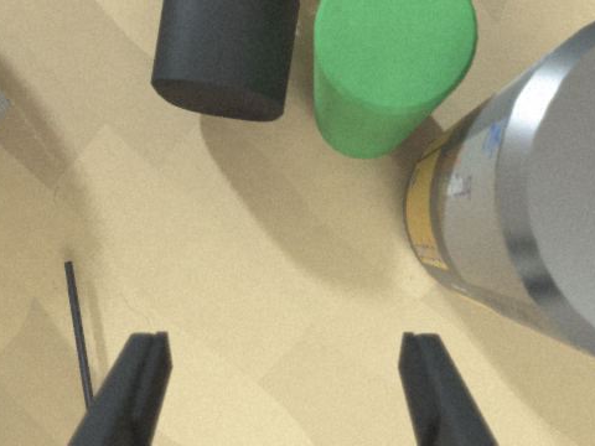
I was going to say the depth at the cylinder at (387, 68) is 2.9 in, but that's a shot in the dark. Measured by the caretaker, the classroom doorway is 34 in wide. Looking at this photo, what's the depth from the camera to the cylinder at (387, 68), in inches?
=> approximately 4.8 in
